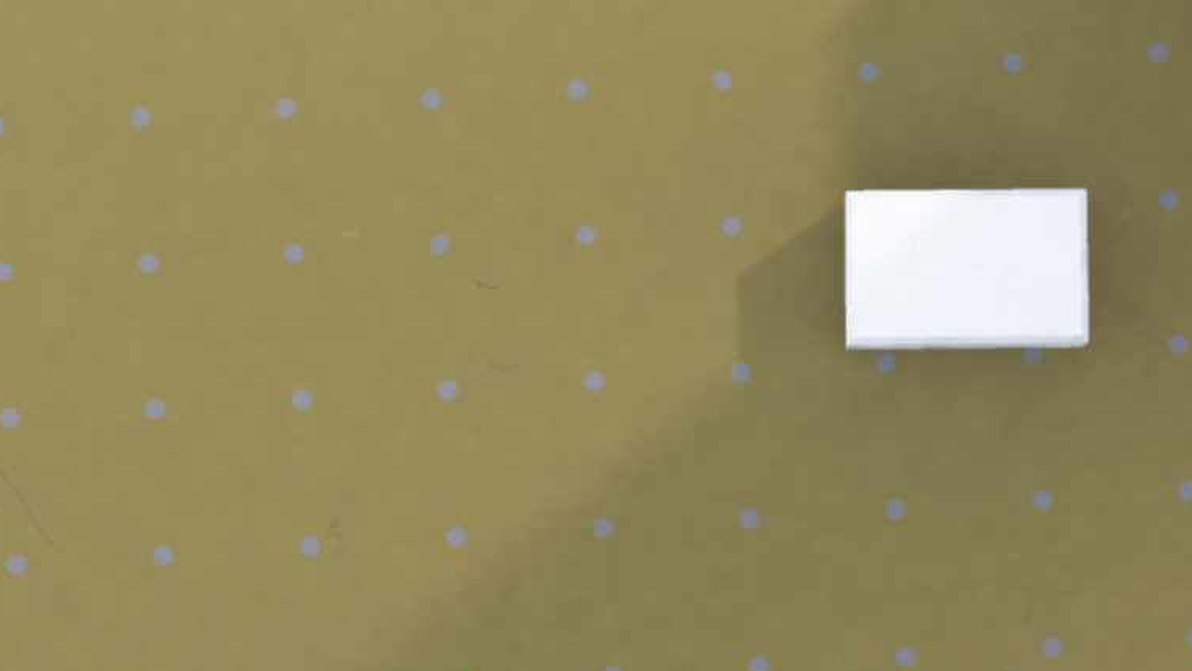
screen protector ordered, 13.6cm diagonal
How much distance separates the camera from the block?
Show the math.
Actual span ≈ 4.1 cm
Edges: (847, 270), (1087, 267)
Span in the image = sqrt((1087 - 847)^2 + (270 - 267)^2) = 240 px
Focal length ≈ 4240 px
Distance from the camera = focal length * actual span / span in the image = 4240 * 4.1 / 240 = 72.4 cm
